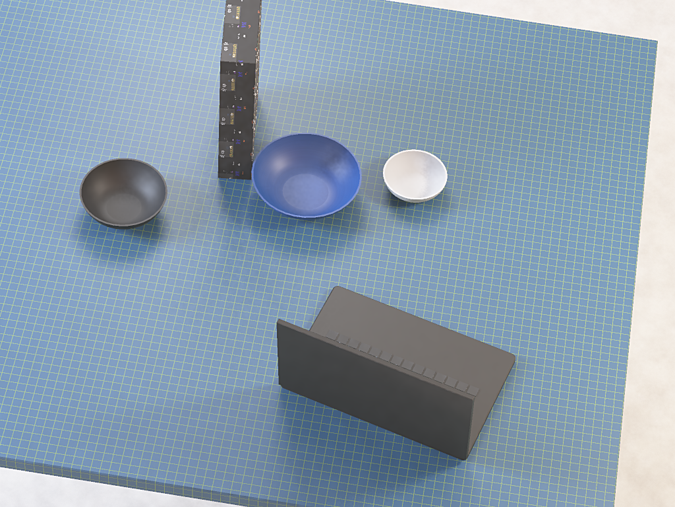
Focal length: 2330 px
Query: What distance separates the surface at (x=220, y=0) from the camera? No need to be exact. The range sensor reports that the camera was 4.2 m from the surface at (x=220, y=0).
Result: 4.2 m
